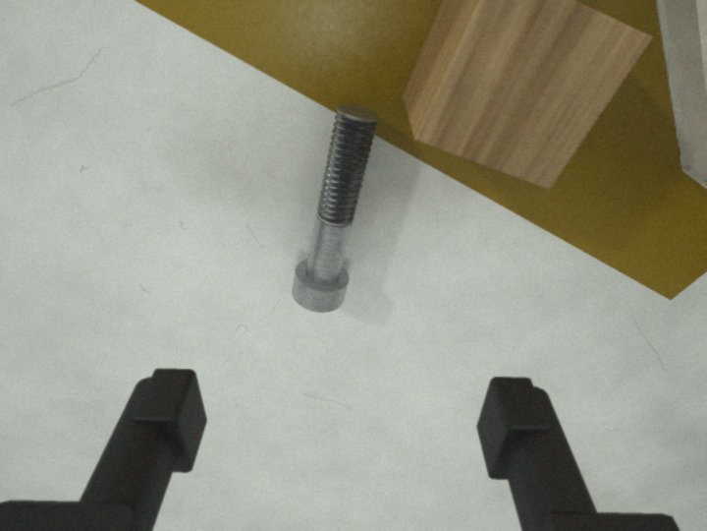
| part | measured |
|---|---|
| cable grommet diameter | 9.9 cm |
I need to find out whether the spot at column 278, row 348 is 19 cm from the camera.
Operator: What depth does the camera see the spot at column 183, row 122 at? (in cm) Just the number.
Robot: 18
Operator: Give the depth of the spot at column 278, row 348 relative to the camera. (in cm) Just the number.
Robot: 26
